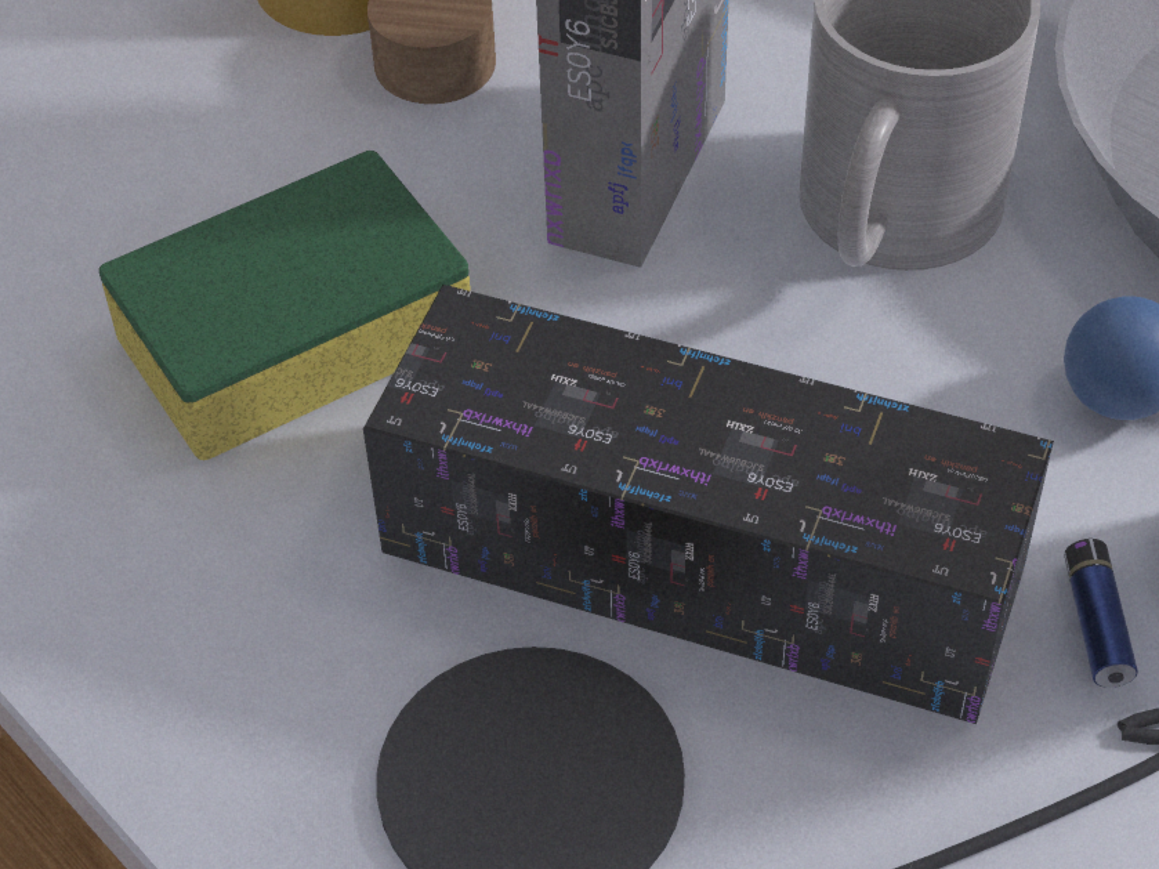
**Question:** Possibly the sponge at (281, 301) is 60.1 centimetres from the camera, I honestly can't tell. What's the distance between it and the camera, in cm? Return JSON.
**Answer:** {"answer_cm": 76.9}

